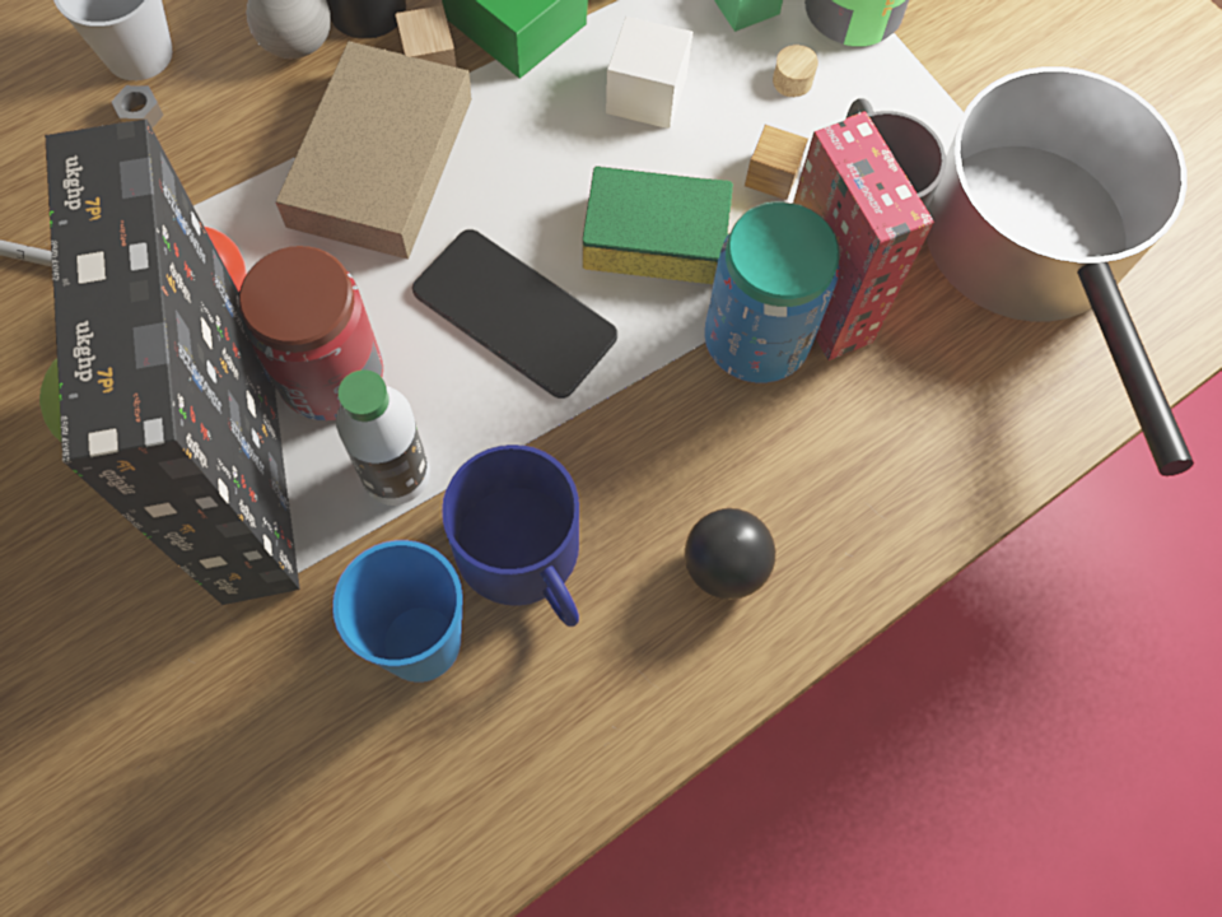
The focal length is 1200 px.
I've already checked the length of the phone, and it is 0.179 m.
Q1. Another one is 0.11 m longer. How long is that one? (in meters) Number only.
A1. 0.289

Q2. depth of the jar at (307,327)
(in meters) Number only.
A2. 0.902

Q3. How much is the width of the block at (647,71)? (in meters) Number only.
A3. 0.07

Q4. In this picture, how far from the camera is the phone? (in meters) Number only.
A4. 1.063

